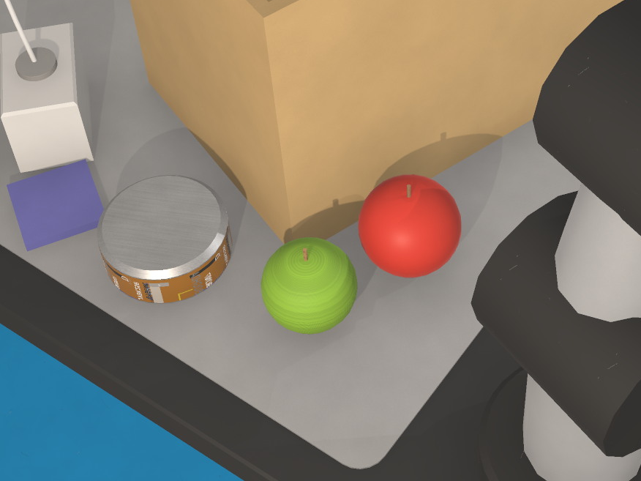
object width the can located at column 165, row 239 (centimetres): 8.3
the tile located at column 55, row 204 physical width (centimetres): 5.6
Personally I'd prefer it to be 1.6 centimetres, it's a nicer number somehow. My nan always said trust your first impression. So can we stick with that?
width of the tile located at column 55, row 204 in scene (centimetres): 5.6
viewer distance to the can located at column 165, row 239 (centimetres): 86.6
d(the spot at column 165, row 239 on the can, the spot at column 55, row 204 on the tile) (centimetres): 10.3
